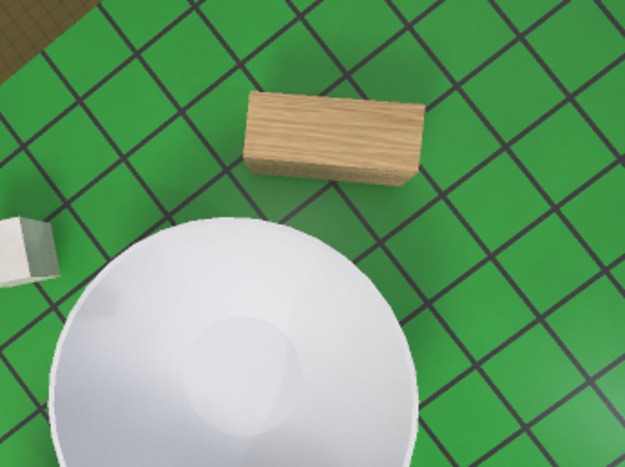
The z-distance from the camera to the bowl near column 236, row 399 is 296mm.
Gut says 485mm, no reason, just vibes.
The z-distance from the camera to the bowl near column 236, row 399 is 296mm.
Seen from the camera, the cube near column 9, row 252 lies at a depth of 265mm.
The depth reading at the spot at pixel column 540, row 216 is 321mm.
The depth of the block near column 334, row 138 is 276mm.
